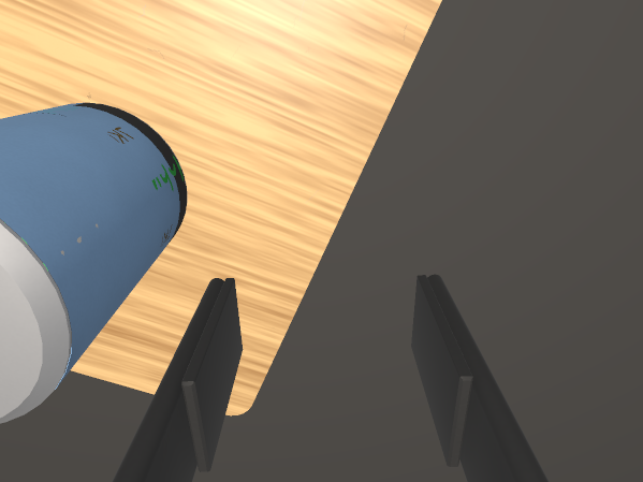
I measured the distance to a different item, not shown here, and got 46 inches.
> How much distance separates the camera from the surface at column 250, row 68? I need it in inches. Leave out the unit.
7
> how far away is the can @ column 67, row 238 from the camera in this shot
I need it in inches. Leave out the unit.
4.2
